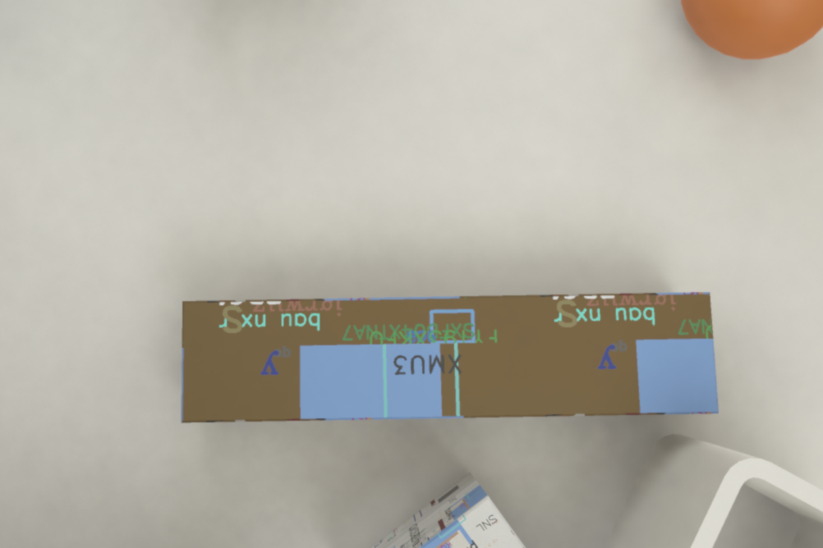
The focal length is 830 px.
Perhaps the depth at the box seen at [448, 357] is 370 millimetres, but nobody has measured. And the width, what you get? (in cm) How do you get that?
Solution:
Distance: about 31.6 cm
Endpoints: (447, 296), (449, 417)
Size in the image = sqrt((449 - 447)^2 + (417 - 296)^2) = 121 px
Actual size = distance * size in the image / focal length = 31.6 * 121 / 830 = 4.6 cm
